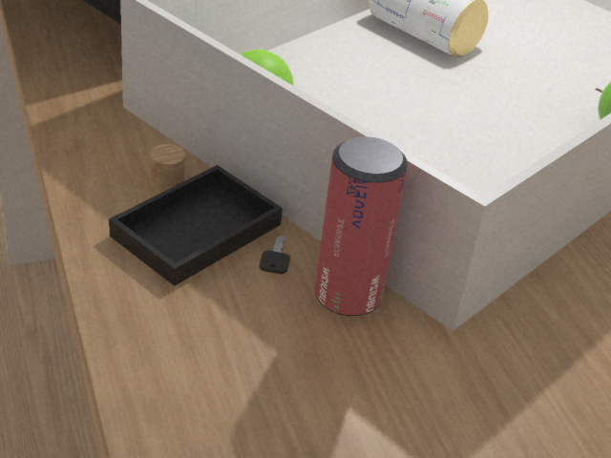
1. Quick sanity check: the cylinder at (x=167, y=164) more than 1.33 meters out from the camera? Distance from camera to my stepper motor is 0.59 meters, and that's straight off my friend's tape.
No
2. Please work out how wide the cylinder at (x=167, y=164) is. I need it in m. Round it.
0.03 meters
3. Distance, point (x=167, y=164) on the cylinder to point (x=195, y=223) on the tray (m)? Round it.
0.06 meters
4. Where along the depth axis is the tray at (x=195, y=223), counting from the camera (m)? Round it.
0.84 meters
